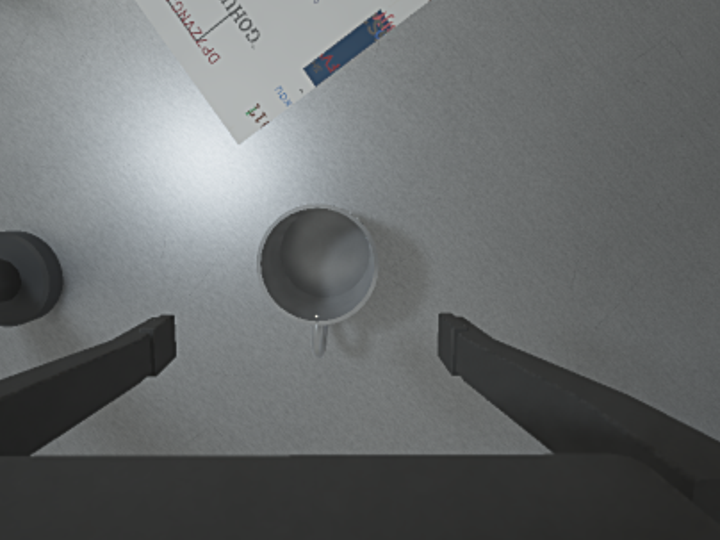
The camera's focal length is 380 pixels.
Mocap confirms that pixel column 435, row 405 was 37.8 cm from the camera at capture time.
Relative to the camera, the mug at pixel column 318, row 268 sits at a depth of 35.1 cm.
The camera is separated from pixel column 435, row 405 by 37.8 cm.
